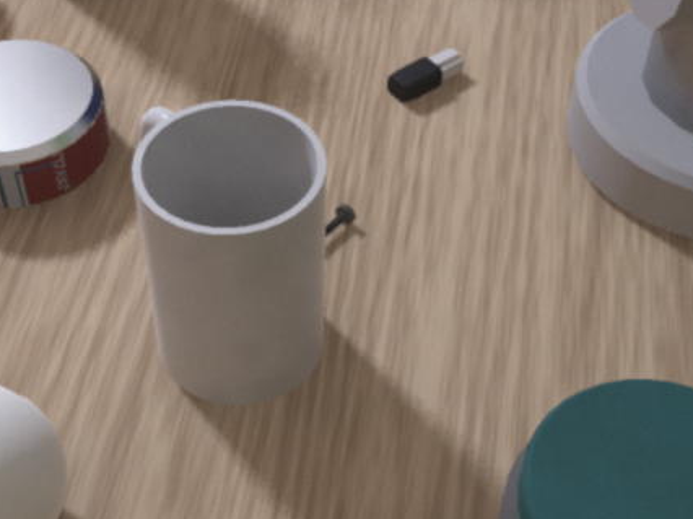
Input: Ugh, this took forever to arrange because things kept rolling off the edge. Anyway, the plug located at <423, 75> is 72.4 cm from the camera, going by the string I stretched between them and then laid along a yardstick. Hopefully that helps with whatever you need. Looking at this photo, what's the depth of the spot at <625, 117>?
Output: 66 cm.
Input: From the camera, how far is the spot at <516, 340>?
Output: The camera is 61 cm from the spot at <516, 340>.
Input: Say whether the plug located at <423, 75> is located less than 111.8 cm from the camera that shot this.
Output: Yes.
